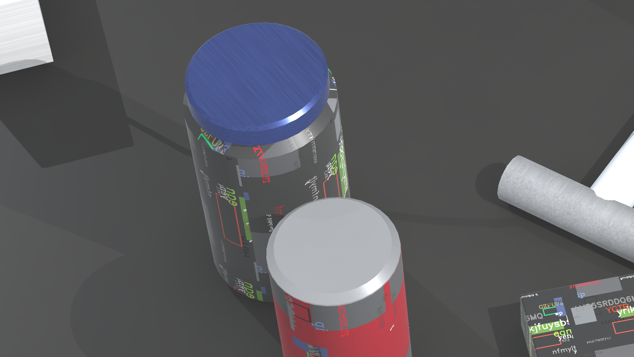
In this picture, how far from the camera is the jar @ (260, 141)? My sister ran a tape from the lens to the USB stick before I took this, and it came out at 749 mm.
1161 mm
